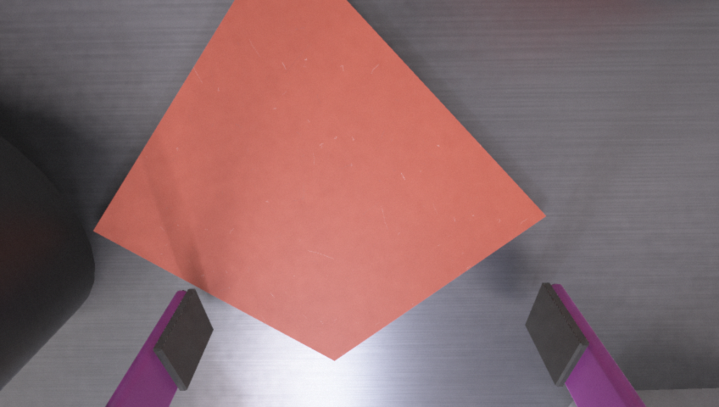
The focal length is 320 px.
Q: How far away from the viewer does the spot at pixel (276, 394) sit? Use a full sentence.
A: The spot at pixel (276, 394) is at a depth of 13.8 cm.
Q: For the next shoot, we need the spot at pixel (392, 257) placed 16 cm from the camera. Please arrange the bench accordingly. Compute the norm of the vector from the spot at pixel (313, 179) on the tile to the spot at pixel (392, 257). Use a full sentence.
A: Going straight from the spot at pixel (313, 179) on the tile to the spot at pixel (392, 257) covers 3.4 cm.
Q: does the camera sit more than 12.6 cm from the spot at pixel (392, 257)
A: no
